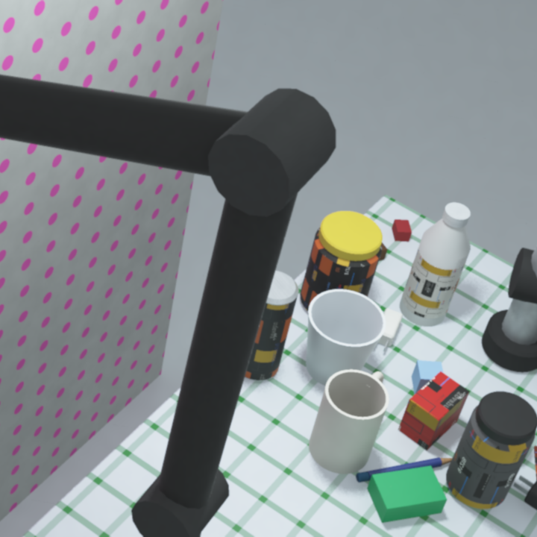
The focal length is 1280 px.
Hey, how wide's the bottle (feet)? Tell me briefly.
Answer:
Just about 0.2 feet.
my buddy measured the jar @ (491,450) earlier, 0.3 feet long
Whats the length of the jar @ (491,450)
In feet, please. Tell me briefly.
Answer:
0.3 feet, as you mentioned.
